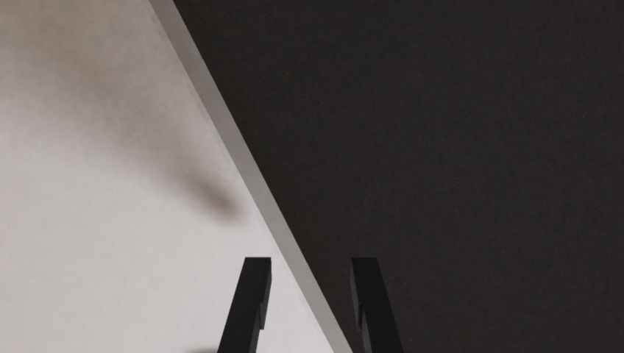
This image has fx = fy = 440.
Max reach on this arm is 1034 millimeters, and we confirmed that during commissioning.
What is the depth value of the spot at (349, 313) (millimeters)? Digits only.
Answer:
949
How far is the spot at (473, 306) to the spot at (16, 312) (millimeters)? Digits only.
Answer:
867
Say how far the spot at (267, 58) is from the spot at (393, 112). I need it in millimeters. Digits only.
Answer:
249
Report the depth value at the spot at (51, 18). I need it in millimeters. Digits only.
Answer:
176
